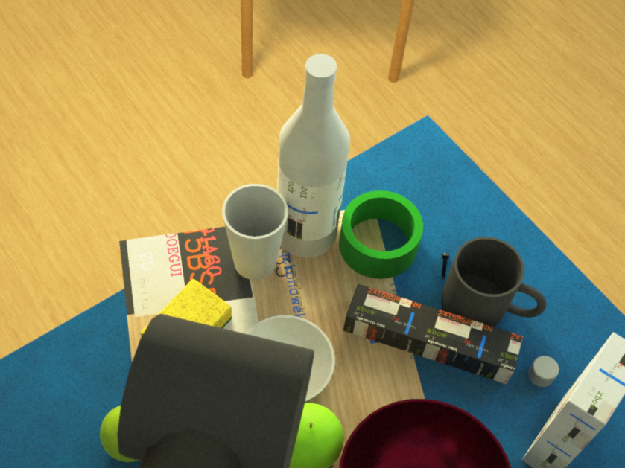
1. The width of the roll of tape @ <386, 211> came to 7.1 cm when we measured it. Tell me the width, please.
7.1 cm
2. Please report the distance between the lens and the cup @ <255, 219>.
84.6 cm.
